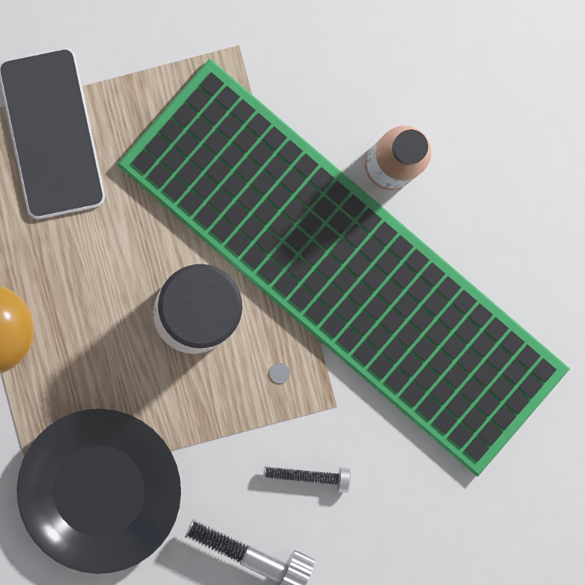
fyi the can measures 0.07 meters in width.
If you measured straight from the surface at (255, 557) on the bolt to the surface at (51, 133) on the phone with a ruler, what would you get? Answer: ~0.36 meters.
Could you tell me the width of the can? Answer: 0.07 meters.
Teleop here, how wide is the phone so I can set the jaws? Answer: ~0.06 meters.
